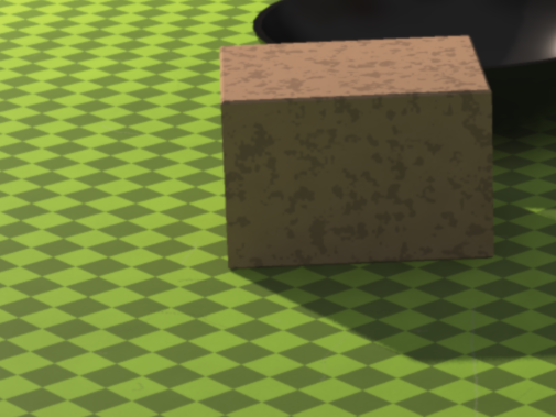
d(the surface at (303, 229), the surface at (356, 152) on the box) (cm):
2.7
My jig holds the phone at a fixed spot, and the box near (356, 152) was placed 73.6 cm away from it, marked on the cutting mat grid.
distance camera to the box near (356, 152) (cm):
73.6
